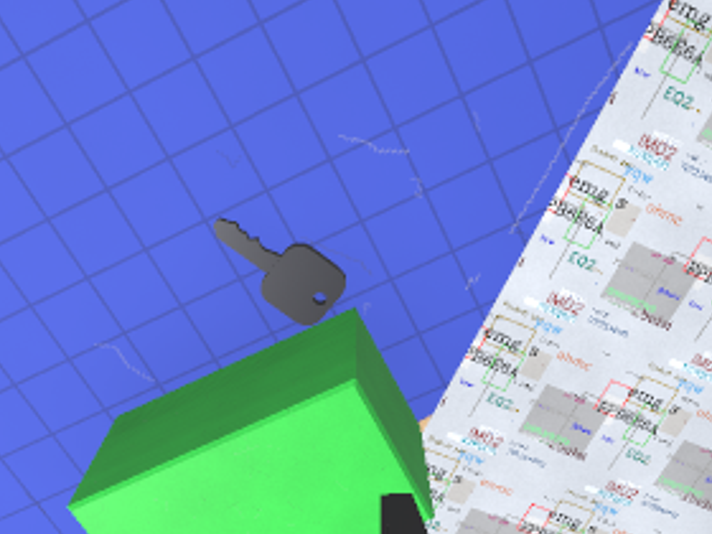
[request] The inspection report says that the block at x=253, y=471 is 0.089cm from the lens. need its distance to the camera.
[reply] It looks closer to 18.3cm, so I'd double-check that 0.089cm.
